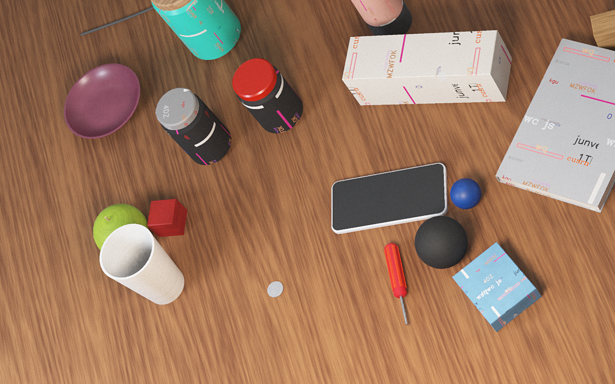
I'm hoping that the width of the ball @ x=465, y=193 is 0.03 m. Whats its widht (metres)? 0.04
